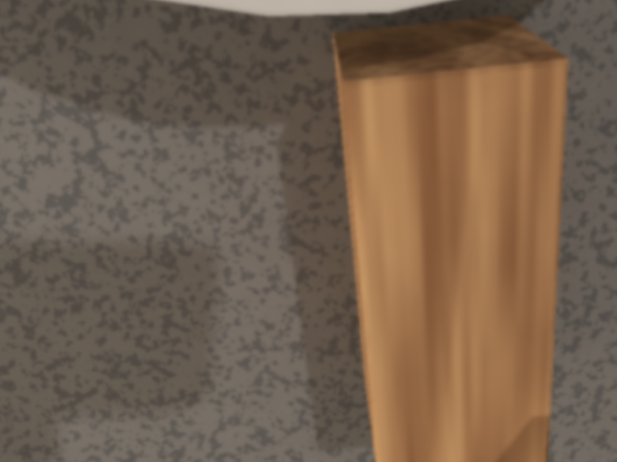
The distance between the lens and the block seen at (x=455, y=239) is 13.7 cm.
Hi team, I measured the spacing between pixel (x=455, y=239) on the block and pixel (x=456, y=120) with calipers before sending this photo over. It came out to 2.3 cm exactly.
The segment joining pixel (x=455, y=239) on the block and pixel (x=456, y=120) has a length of 2.3 cm.
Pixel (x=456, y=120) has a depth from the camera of 13 cm.
